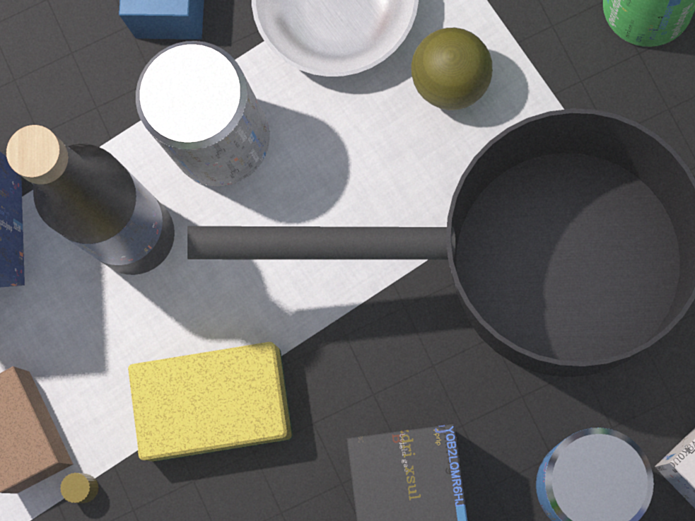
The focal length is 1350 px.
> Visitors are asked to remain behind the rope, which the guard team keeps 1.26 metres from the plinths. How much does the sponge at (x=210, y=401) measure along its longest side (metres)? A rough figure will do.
Approx. 0.11 metres.
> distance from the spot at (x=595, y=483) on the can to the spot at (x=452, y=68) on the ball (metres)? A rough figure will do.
Approx. 0.31 metres.
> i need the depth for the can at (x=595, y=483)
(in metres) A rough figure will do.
Approx. 0.82 metres.
